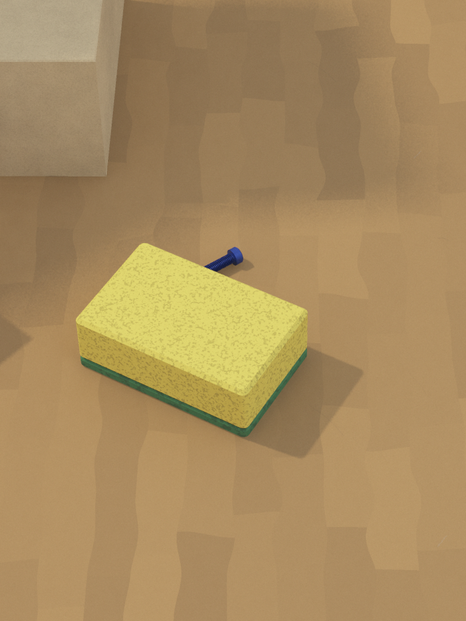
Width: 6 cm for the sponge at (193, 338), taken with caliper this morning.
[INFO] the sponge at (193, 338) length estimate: 8.8 cm
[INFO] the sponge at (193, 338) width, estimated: 6 cm
